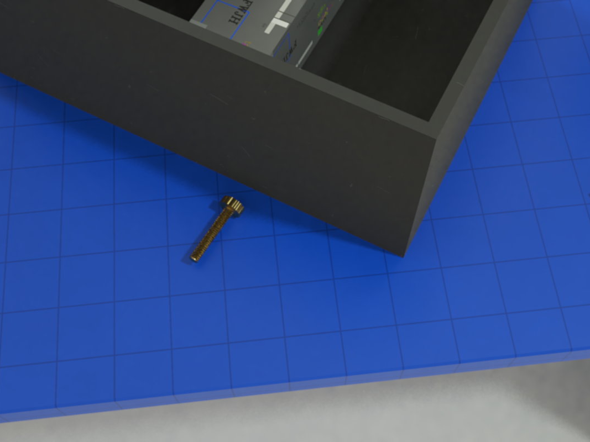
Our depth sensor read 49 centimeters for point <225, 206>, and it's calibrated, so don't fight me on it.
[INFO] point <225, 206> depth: 49 centimeters
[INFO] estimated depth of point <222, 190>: 51 centimeters
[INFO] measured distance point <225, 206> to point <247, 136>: 6 centimeters
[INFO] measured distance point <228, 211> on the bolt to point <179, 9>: 17 centimeters
